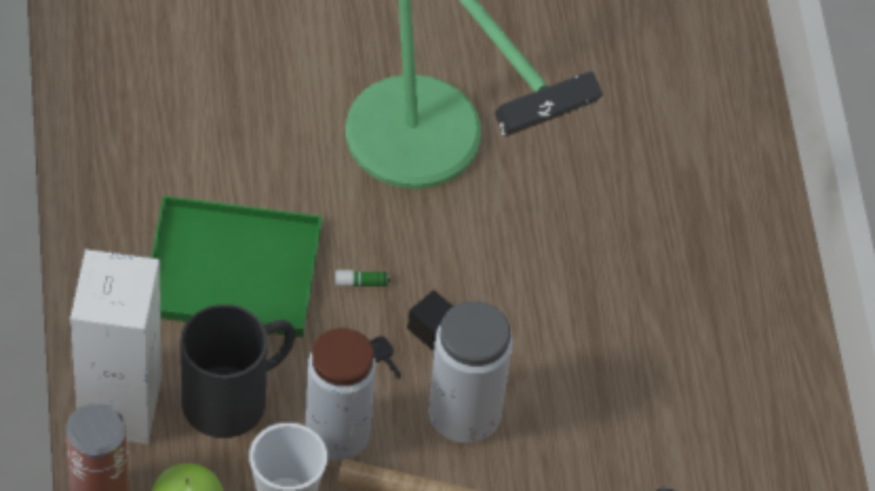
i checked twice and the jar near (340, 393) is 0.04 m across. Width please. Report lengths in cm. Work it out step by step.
Real size ~ 4.0 cm, as given
Answer: 4.0 cm
